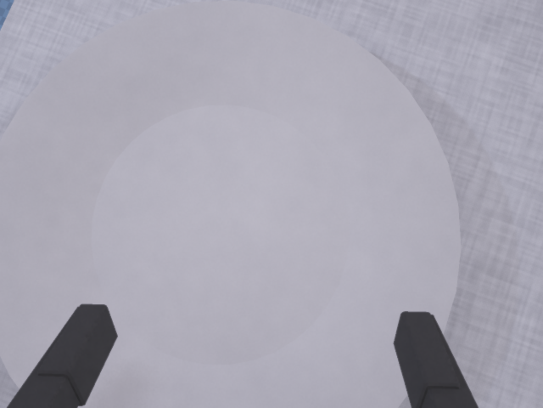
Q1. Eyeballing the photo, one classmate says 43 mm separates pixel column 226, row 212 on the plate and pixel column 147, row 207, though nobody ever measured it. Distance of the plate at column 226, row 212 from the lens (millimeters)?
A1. Roughly 200 mm from the viewpoint.

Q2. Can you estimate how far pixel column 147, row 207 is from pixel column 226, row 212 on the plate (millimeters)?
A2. ~44 mm

